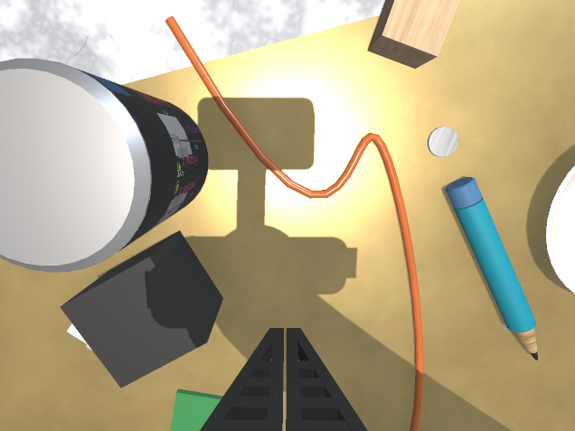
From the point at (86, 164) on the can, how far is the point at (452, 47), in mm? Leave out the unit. 213
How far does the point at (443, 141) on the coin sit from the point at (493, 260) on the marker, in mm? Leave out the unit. 83
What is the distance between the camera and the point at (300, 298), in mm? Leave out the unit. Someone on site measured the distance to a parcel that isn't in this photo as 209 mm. 248
